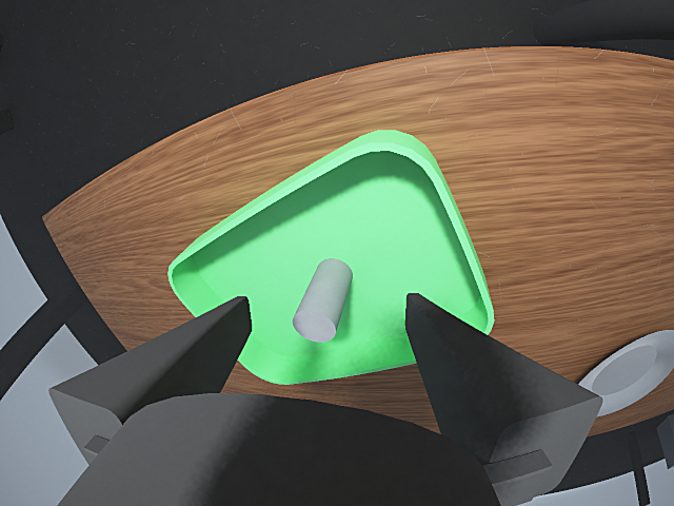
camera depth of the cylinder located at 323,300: 22 cm
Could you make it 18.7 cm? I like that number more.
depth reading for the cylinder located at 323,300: 22 cm
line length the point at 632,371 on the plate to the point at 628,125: 34.2 cm
